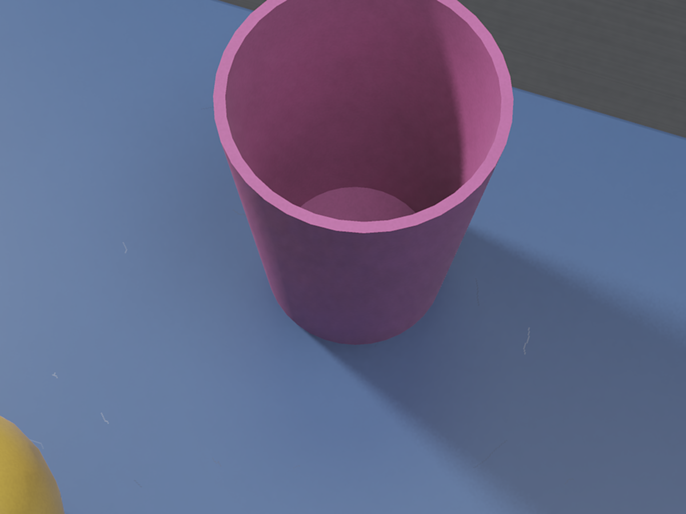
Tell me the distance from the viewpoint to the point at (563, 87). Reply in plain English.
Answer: That's 36.4 inches.
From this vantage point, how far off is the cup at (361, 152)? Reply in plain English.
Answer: Its depth is about 22.5 inches.
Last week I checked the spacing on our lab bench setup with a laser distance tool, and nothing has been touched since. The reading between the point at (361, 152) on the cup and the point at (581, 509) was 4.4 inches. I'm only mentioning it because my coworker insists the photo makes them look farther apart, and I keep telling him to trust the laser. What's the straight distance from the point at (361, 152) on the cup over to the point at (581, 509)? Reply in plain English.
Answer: It's 4.4 inches.
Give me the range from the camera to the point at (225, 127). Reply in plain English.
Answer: The depth is 17.4 inches.
